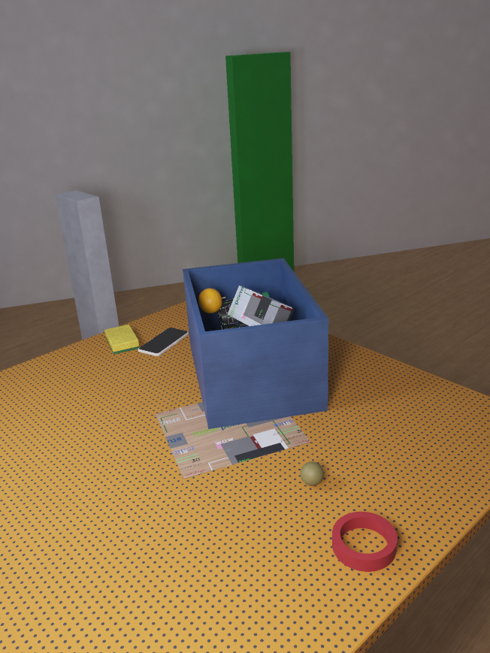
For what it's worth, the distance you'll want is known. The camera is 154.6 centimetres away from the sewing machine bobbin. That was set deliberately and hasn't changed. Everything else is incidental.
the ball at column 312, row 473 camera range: 105.8 centimetres
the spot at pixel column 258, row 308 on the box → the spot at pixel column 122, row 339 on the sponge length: 46.8 centimetres
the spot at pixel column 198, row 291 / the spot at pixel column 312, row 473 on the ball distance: 62.2 centimetres
